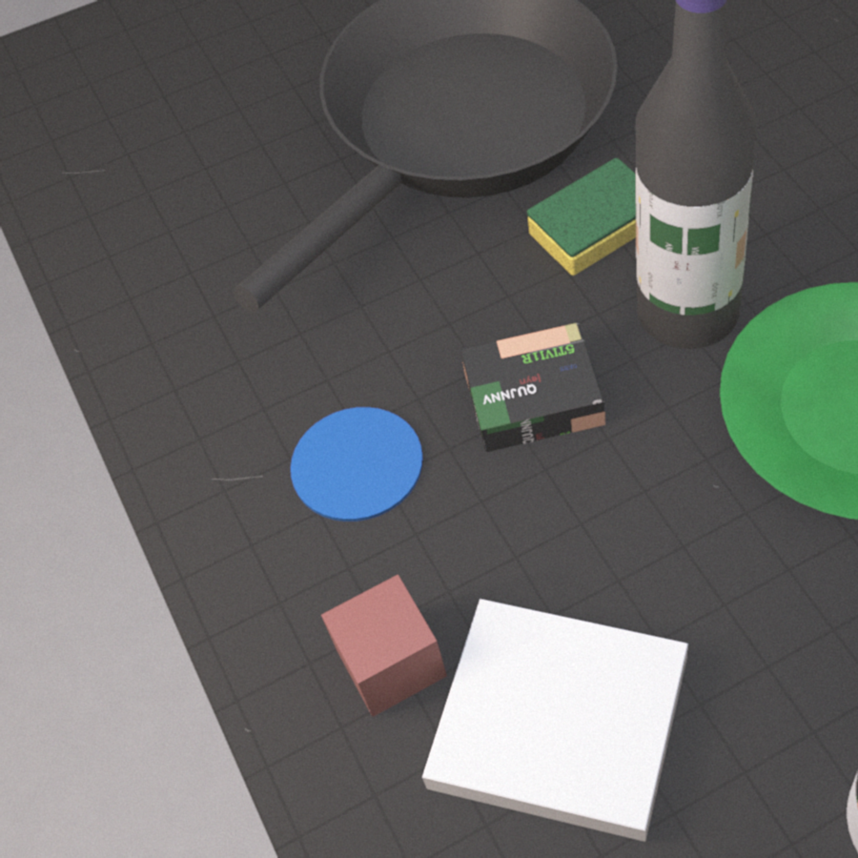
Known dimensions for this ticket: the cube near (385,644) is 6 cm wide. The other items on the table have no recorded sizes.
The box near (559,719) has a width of 15 cm.
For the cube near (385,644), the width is 6 cm.
